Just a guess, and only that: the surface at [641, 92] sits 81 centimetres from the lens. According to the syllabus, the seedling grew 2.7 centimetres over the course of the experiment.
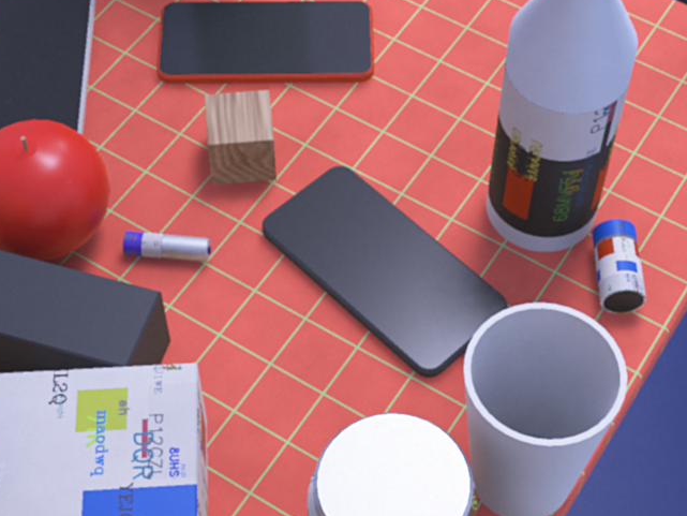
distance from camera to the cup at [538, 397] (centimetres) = 75.2
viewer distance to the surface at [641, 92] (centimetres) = 92.1
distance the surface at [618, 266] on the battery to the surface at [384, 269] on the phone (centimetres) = 13.6
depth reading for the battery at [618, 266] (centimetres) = 81.4
